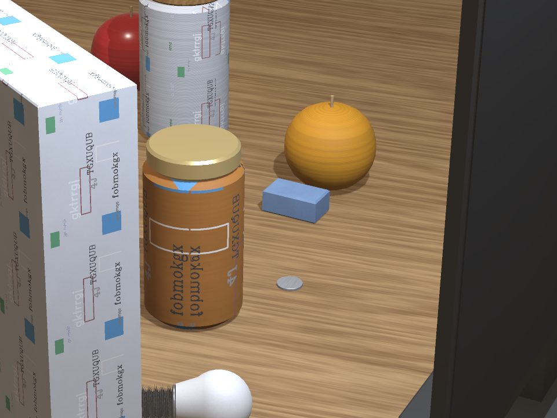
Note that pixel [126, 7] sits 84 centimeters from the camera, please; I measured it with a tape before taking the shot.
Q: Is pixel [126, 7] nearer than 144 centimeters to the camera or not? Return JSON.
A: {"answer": true}
